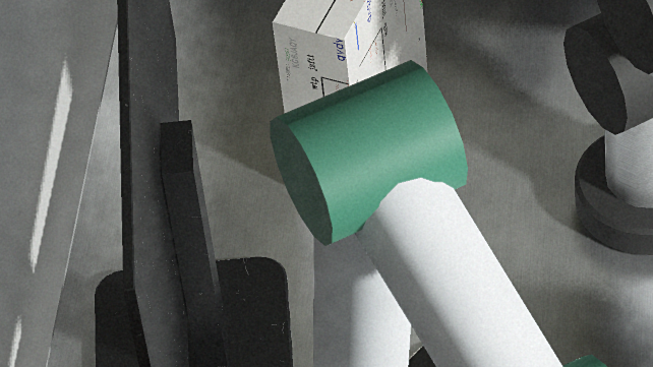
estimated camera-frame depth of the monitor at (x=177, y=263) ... 2.4 meters
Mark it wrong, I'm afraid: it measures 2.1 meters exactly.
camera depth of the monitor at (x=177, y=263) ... 2.1 meters
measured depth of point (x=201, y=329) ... 2.2 meters
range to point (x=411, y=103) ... 1.4 meters
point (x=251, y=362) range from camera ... 2.2 meters
